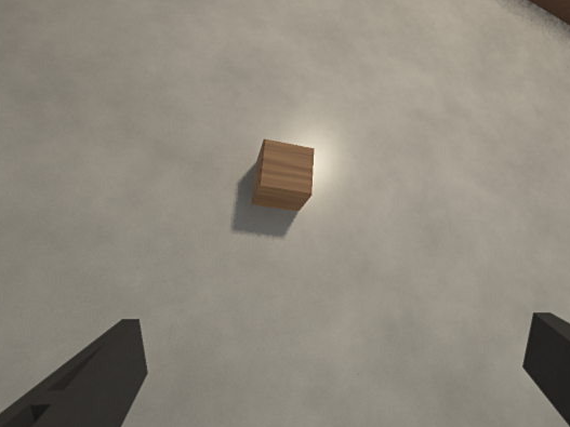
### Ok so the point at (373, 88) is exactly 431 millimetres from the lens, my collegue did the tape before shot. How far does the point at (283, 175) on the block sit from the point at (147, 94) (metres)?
0.171 m

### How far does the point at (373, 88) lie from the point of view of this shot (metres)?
0.431 m

